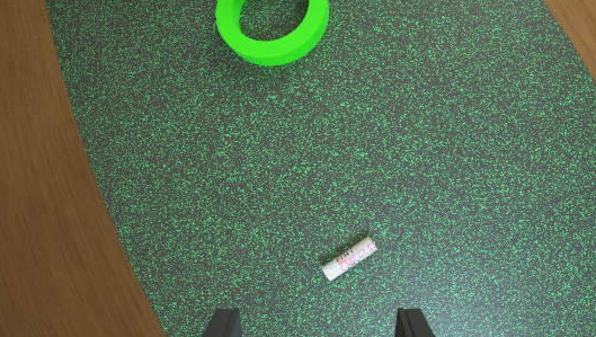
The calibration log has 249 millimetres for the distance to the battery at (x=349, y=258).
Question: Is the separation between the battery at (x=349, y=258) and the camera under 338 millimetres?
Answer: Yes

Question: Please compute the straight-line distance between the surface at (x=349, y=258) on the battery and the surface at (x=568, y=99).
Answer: Approximately 186 millimetres

